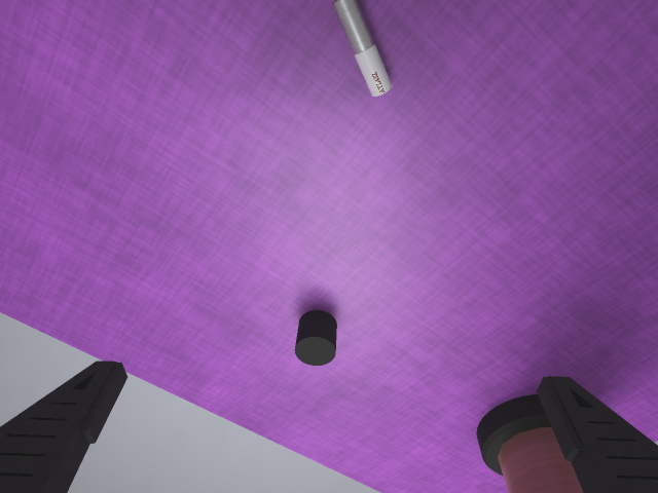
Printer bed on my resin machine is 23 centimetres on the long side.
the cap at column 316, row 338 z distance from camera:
27 centimetres
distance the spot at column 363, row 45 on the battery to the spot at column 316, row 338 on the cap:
17 centimetres
